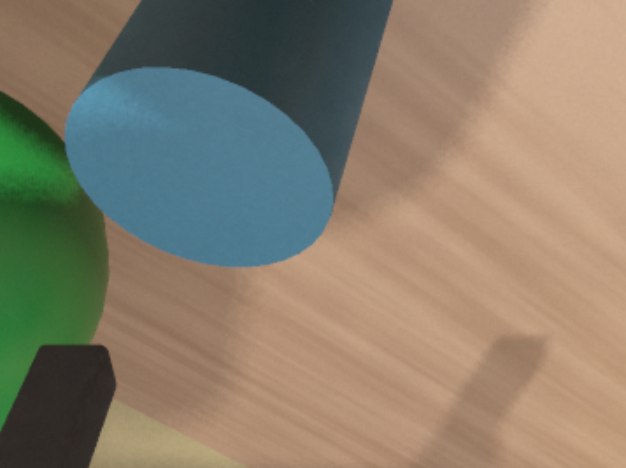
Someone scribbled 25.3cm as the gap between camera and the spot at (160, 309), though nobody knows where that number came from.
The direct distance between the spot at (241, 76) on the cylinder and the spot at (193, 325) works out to 13.9cm.
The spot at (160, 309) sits 20.5cm from the camera.
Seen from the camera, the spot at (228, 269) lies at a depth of 18.8cm.
